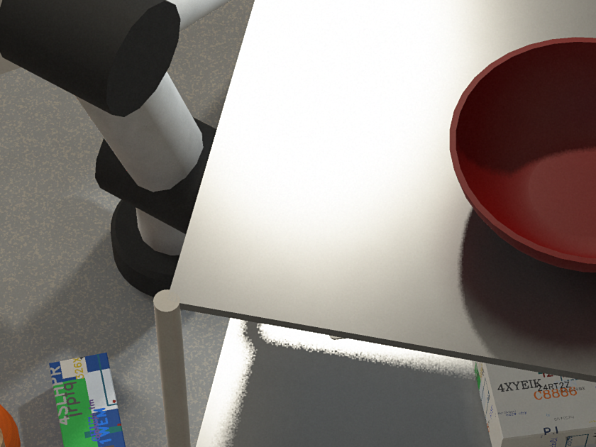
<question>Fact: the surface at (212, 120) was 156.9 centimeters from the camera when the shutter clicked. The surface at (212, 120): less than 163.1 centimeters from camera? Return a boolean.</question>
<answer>True</answer>
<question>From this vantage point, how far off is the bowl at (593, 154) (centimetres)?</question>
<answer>86.5</answer>
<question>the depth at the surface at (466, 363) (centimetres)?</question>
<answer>101.1</answer>
